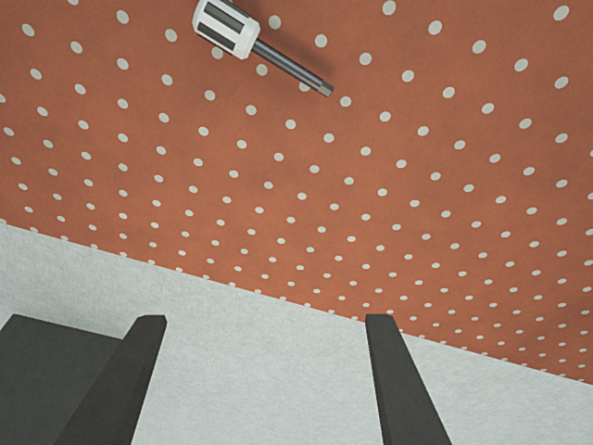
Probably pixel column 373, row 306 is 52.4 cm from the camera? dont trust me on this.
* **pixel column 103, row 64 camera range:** 28.3 cm.
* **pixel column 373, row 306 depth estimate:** 47.4 cm.
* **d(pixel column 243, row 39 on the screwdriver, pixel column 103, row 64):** 12.8 cm.
